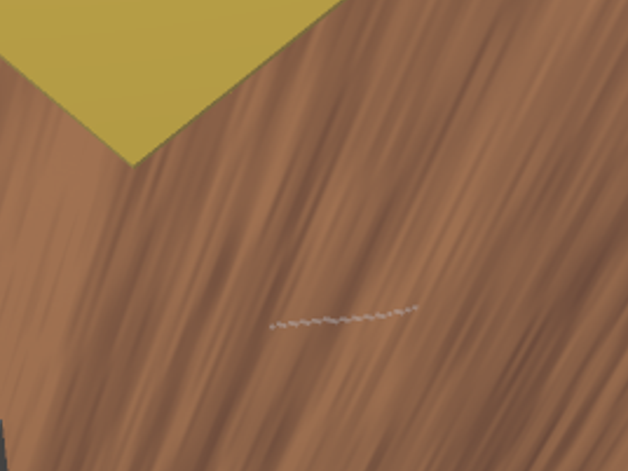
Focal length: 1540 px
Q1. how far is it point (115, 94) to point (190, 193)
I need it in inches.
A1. About 1.7 in.

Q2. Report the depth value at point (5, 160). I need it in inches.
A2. Close to 8 in.

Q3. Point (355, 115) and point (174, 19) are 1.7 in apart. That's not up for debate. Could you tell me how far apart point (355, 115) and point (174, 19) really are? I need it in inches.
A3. Using the given value, 1.7 in.

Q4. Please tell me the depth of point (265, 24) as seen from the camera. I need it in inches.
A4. 6.1 in from the camera.

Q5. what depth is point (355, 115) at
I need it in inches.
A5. 7.5 in.

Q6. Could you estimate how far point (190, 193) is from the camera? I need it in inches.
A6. Depth: 7.8 in.

